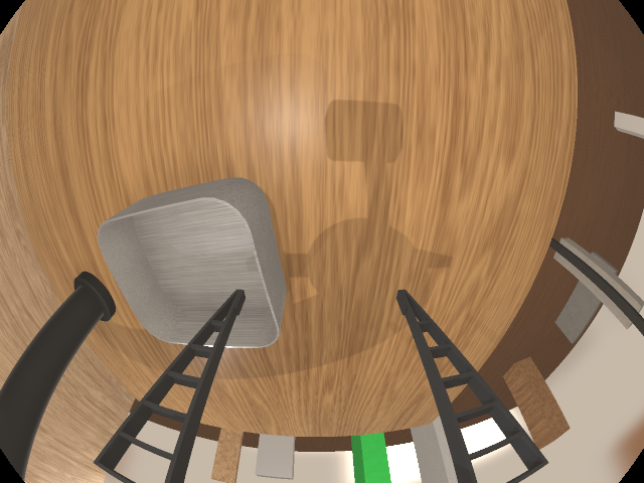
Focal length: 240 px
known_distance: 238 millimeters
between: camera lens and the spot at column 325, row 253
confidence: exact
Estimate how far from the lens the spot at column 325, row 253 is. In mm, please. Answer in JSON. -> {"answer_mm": 238}
